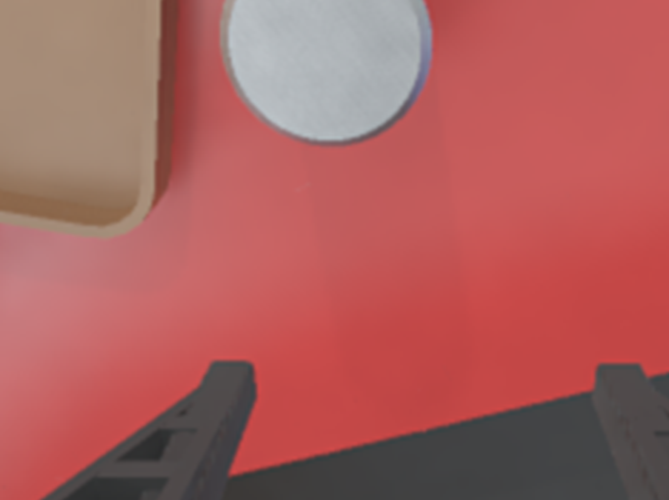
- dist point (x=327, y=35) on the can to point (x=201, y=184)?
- approx. 17.2 centimetres
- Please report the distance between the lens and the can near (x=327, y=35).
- approx. 21.9 centimetres
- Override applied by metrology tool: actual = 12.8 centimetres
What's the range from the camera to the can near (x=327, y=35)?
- 12.8 centimetres
